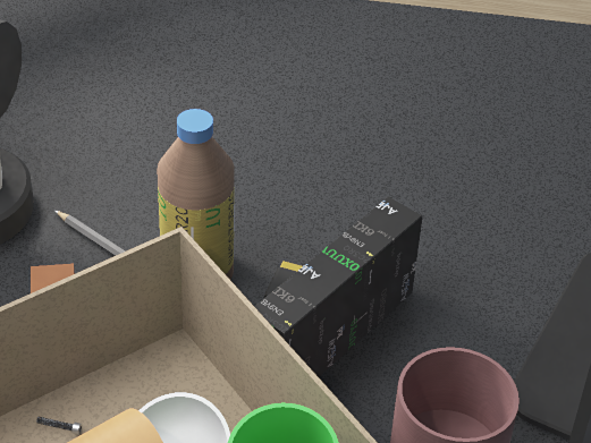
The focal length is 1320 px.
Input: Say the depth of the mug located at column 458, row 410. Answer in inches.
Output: 43.2 inches.
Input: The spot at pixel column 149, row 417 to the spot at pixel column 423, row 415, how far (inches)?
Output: 9.5 inches.
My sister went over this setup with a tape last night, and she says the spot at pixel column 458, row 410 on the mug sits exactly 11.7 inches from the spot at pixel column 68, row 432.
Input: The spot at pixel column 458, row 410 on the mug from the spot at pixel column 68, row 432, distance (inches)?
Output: 11.7 inches.
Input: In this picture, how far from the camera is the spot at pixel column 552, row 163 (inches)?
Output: 49.3 inches.
